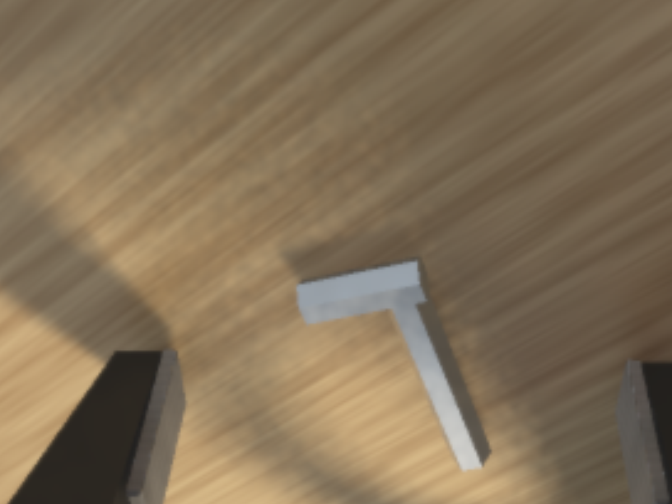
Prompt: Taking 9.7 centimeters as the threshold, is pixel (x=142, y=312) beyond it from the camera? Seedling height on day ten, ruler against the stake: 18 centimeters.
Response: Yes

